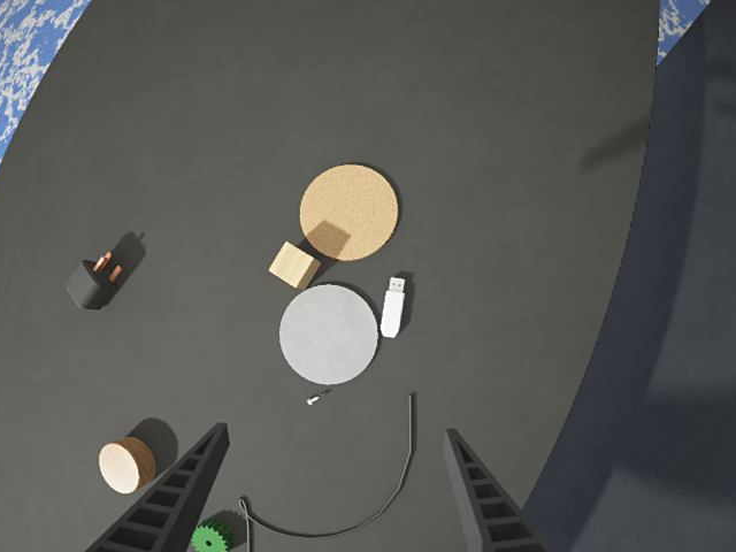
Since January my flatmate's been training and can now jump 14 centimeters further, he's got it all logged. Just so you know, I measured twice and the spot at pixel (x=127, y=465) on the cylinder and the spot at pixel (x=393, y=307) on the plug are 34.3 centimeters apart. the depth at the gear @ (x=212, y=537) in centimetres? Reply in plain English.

The gear @ (x=212, y=537) sits 37.8 centimeters from the camera.

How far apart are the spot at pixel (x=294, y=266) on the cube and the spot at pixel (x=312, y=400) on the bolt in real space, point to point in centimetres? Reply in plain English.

Going straight from the spot at pixel (x=294, y=266) on the cube to the spot at pixel (x=312, y=400) on the bolt covers 13.4 centimeters.

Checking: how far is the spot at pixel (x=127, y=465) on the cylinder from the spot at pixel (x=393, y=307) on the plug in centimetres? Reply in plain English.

The vector from the spot at pixel (x=127, y=465) on the cylinder to the spot at pixel (x=393, y=307) on the plug has a length of 34.3 centimeters.

